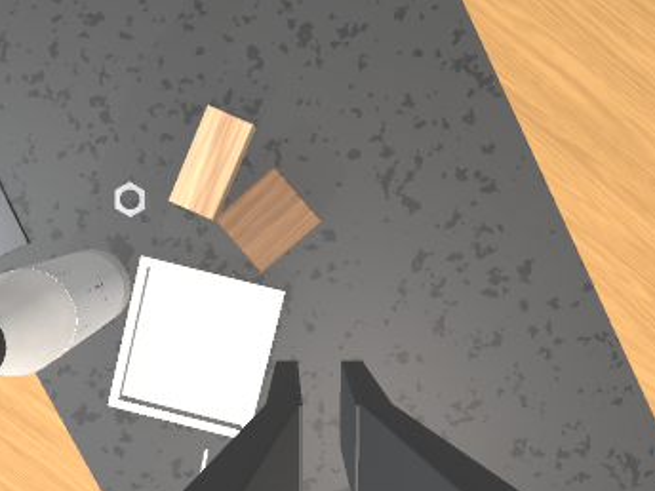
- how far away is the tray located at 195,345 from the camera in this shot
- Roughly 37 centimetres.
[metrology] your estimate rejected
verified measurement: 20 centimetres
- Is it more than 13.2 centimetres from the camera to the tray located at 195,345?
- Yes.
